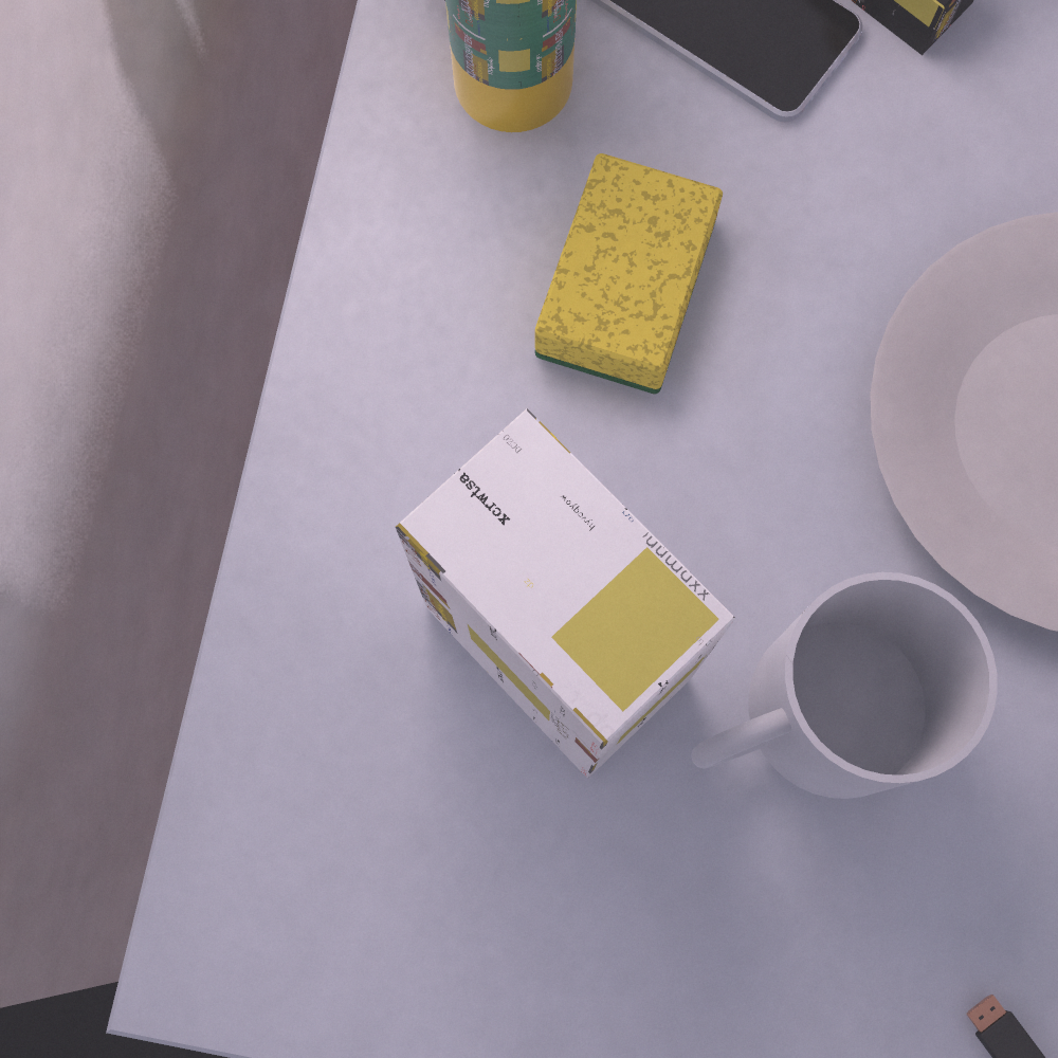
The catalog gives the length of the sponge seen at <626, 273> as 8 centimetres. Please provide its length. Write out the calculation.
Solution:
Physical size ≈ 8.0 cm (your figure)
There's nothing to calculate: the length is 8.0 cm.
